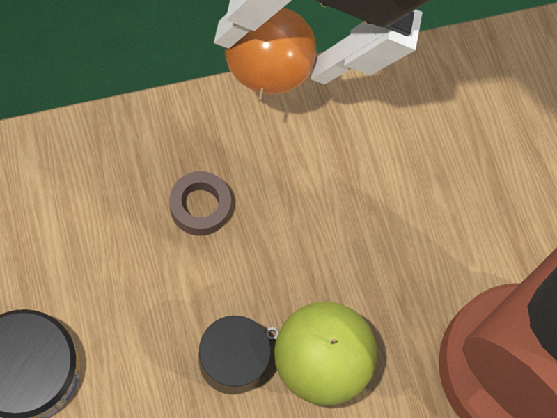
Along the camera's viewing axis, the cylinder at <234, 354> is 72.9cm out.
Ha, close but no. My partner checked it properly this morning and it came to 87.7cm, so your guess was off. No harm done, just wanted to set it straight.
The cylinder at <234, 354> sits 87.7cm from the camera.
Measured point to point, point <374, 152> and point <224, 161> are 16.2cm apart.
